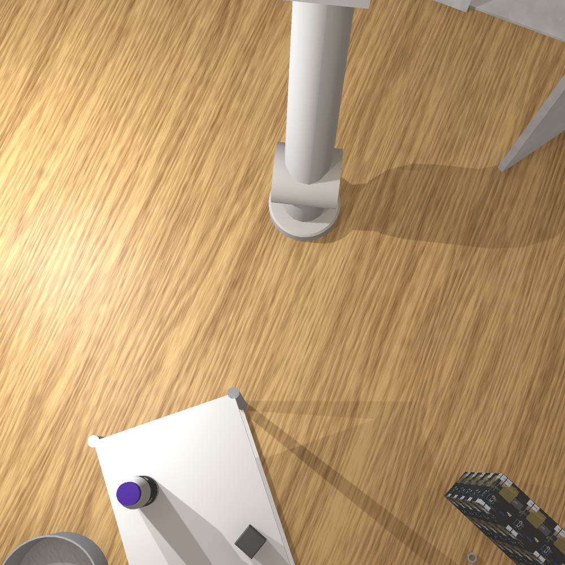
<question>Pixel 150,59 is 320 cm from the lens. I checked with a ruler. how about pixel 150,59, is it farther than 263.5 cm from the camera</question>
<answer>Yes</answer>
